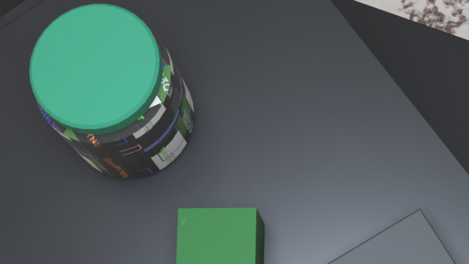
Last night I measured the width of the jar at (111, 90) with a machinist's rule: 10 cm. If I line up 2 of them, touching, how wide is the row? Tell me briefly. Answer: That comes to 20 cm.
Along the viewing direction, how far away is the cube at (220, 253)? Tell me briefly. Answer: The depth is 80.5 cm.
